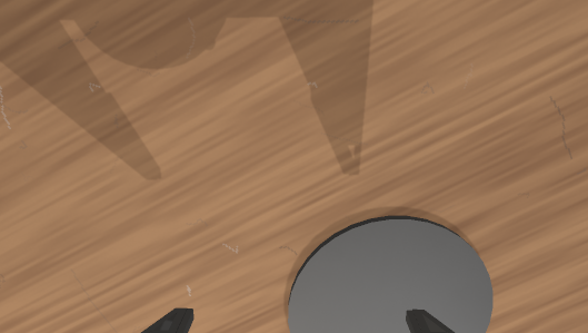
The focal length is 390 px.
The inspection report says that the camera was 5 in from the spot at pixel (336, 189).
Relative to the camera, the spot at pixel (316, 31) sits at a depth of 5 in.
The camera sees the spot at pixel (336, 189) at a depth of 5 in.
